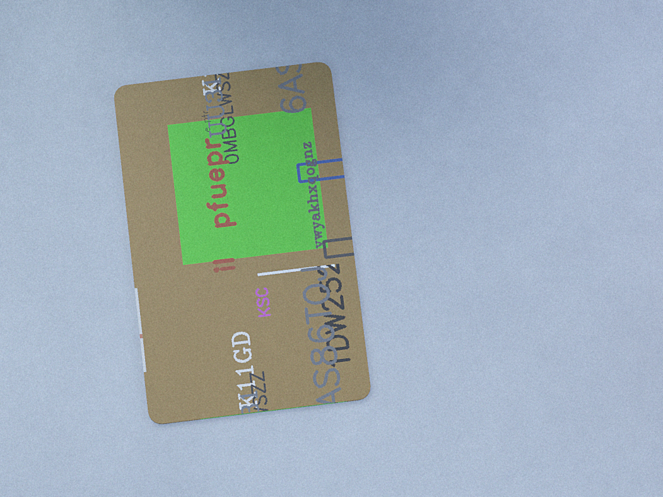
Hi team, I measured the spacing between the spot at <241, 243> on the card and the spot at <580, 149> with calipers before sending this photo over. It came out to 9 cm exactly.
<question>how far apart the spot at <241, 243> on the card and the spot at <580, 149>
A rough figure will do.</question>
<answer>9 cm</answer>
